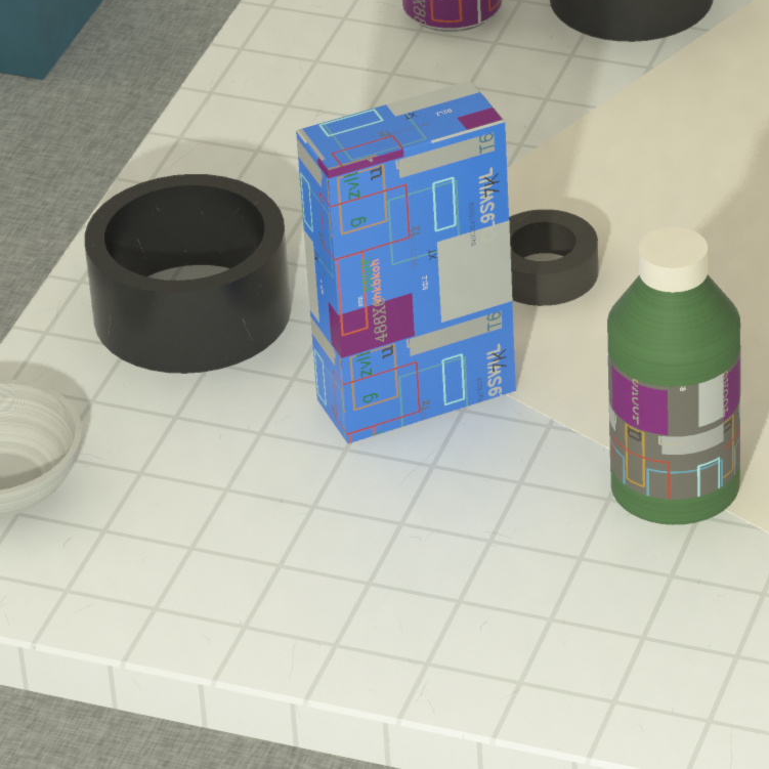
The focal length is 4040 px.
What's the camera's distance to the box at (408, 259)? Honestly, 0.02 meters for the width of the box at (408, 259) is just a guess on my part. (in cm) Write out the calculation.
True size ~ 9.2 cm
Edges: (307, 270), (509, 254)
Apparent size = sqrt((509 - 307)**2 + (270 - 254)**2) = 203 px
Depth = focal length * true size / apparent size = 4040 * 9.2 / 203 = 183.1 cm
